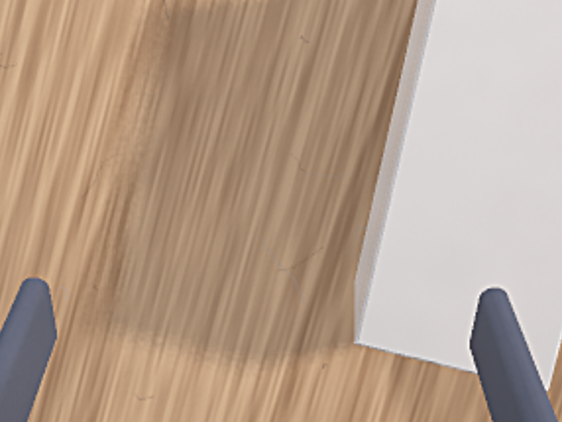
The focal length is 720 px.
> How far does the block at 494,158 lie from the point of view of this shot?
18 centimeters.
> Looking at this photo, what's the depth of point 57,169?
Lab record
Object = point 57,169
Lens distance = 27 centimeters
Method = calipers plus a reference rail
27 centimeters.
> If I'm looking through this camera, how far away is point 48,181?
27 centimeters.
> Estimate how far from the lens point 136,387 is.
28 centimeters.
